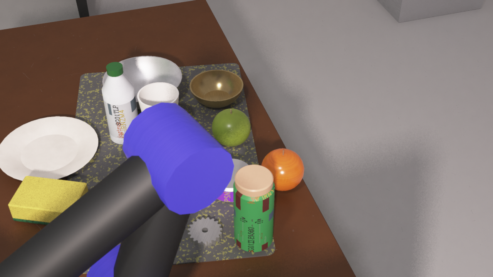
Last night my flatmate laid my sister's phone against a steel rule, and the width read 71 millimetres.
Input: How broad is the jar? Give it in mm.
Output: My estimate is 63mm.
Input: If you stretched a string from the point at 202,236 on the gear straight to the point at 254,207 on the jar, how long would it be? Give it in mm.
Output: About 134mm, straight-line.
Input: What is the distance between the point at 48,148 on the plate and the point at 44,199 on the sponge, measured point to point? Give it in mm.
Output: Close to 180mm.
